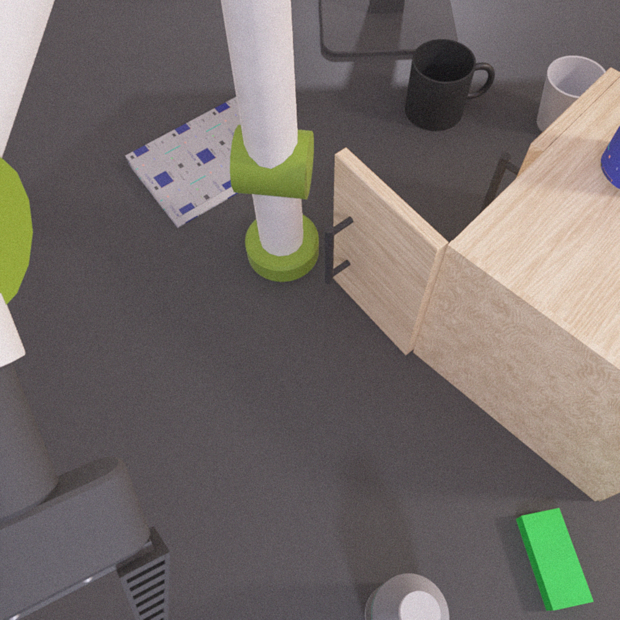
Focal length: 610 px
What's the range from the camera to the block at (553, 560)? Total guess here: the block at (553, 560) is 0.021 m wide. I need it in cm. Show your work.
True span ~ 4.5 cm
Opposite edges: (531, 567), (574, 553)
Span in the image = sqrt((574 - 531)**2 + (567 - 553)**2) = 45 px
Distance = focal length * true span / span in the image = 610 * 4.5 / 45 = 61.0 cm
